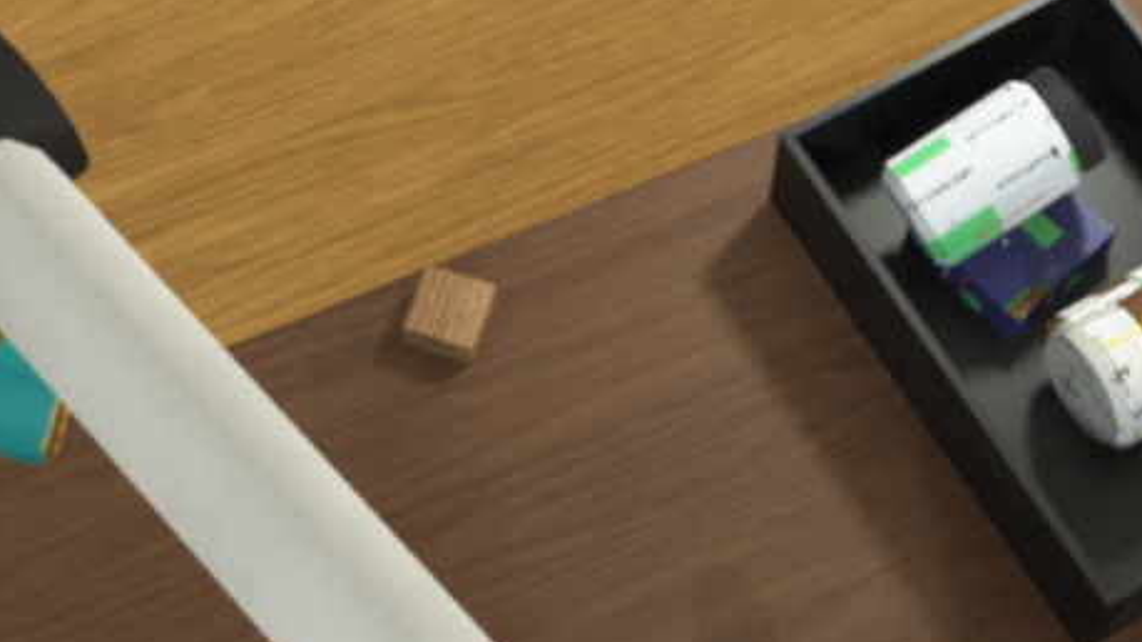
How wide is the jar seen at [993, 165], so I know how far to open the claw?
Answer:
0.06 meters
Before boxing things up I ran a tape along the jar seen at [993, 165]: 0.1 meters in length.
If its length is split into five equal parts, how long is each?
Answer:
0.02 meters
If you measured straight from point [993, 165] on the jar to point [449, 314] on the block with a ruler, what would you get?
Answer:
0.28 meters
